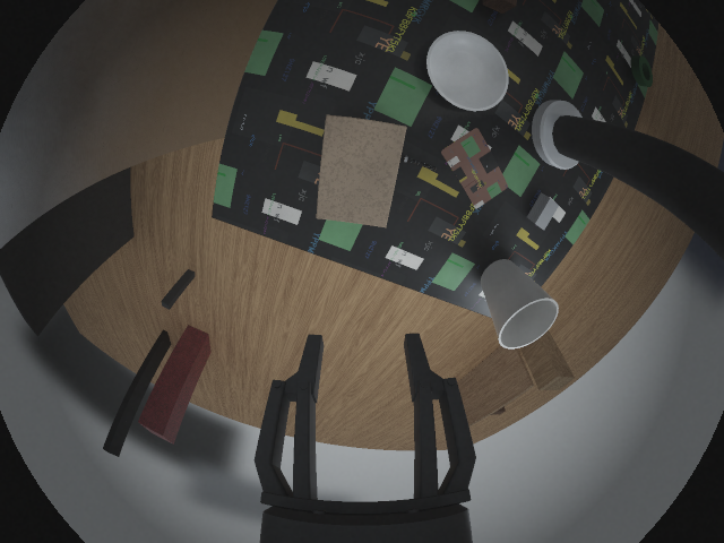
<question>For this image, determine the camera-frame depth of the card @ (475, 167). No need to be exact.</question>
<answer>~0.24 meters</answer>
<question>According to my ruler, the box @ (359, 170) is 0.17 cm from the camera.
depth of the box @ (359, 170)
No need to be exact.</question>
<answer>About 0.17 meters, going by the photo. Is 0.17 cm a typo?</answer>
